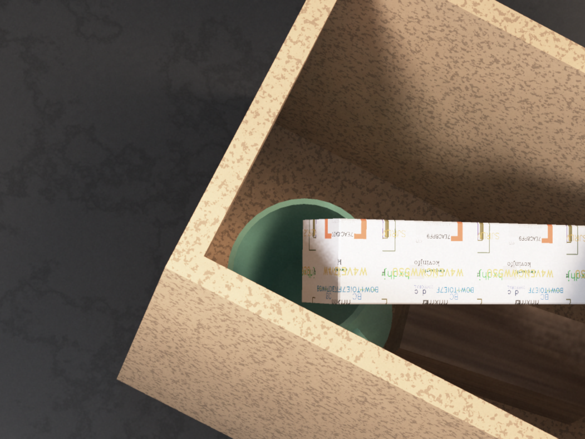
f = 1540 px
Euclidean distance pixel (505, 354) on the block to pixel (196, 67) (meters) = 0.259
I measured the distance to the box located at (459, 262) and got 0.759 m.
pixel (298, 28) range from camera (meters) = 0.728
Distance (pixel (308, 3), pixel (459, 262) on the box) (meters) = 0.147
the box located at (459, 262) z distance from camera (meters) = 0.759
